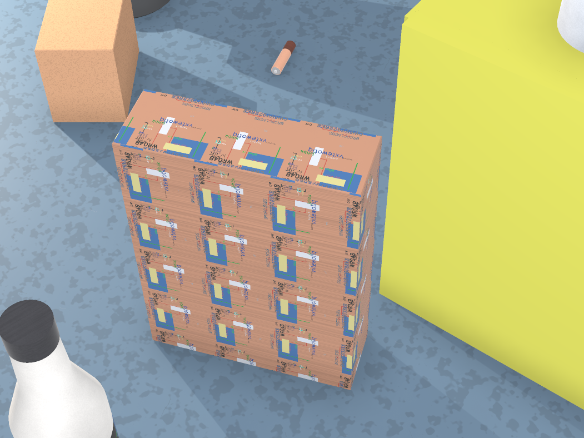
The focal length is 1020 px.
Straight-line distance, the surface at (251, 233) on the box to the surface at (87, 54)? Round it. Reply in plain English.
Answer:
The surface at (251, 233) on the box and the surface at (87, 54) are 13 inches apart.
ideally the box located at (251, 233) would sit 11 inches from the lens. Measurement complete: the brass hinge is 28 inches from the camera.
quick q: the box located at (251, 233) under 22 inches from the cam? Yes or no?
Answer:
no
